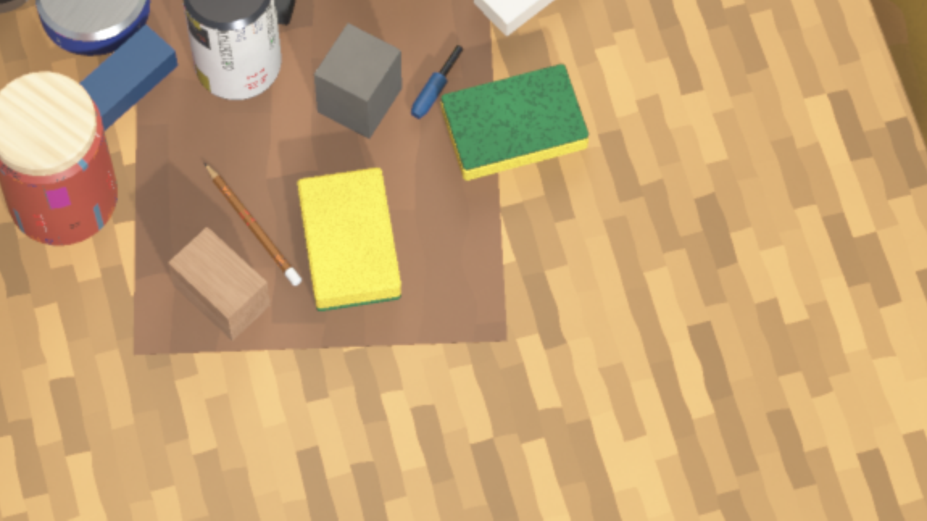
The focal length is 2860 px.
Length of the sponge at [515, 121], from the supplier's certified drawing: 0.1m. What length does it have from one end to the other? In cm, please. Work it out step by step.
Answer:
True span = 10.0 cm (as stated)
There's nothing to calculate: the length is 10.0 cm.
